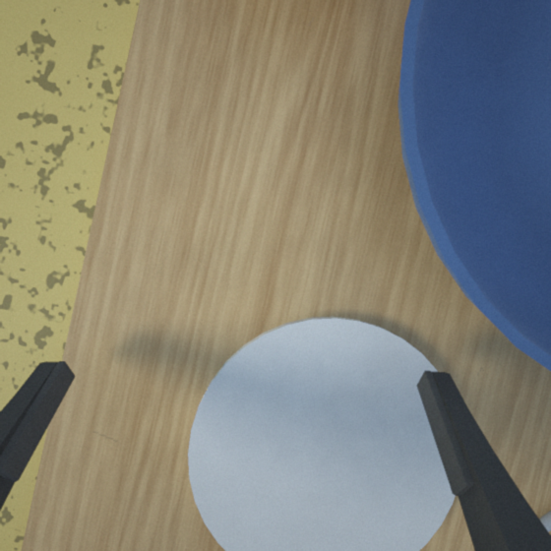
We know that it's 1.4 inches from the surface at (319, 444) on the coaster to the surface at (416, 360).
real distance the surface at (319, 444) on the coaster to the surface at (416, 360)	1.4 inches.
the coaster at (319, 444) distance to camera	3.6 inches.
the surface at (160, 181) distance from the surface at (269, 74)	1.6 inches.
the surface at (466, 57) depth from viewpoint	3.3 inches.
